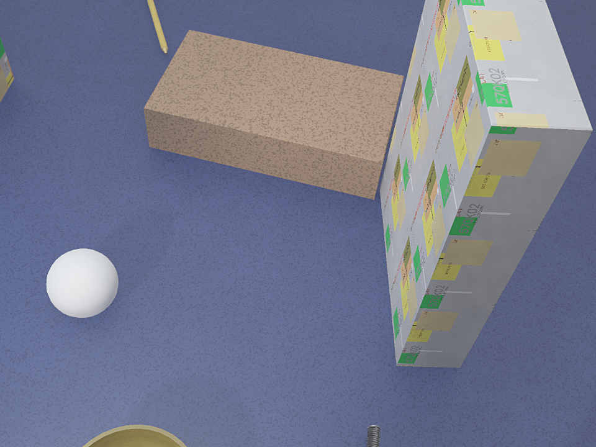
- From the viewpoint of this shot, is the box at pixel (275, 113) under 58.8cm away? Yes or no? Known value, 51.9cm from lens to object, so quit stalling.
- Yes.
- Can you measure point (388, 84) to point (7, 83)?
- 31.4cm
